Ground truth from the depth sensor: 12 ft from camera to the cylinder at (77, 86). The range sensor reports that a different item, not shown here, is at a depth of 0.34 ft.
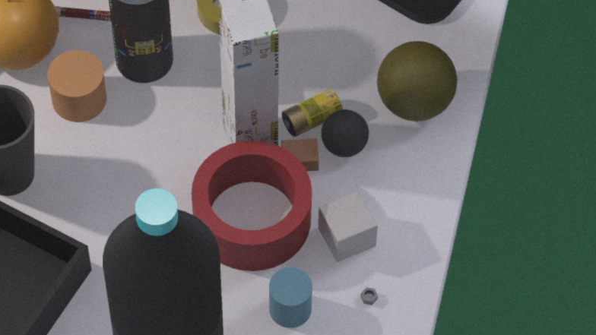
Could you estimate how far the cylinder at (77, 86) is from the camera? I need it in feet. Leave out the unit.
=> 12
